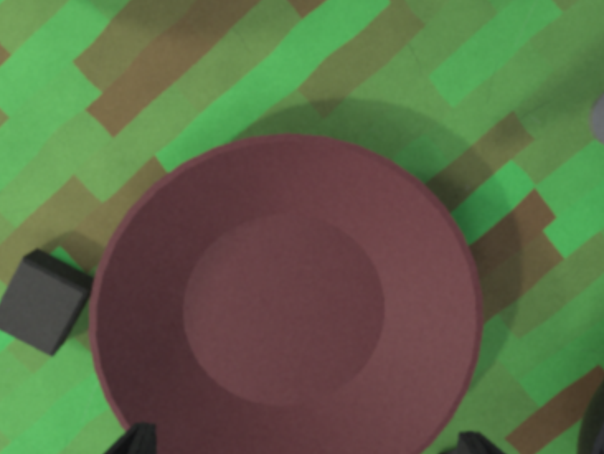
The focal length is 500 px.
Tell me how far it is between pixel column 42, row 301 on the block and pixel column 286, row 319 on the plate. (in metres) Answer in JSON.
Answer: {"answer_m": 0.104}
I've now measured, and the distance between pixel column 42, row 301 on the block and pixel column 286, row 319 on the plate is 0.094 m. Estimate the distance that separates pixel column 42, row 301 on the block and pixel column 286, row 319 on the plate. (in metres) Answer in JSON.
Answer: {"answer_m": 0.094}
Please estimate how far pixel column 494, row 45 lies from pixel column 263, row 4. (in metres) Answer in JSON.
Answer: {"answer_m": 0.089}
